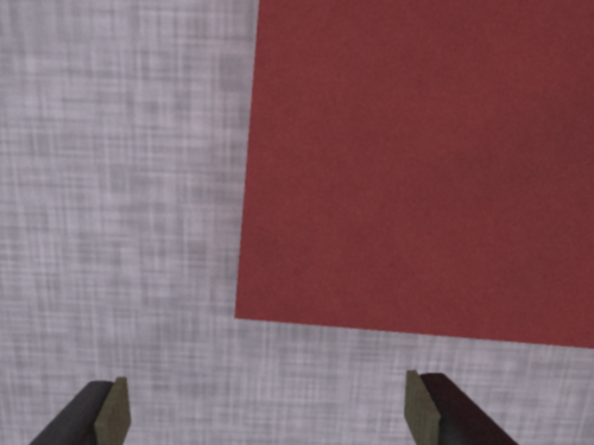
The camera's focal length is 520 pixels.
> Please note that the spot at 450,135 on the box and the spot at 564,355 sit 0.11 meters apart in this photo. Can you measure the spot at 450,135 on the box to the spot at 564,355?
0.11 meters
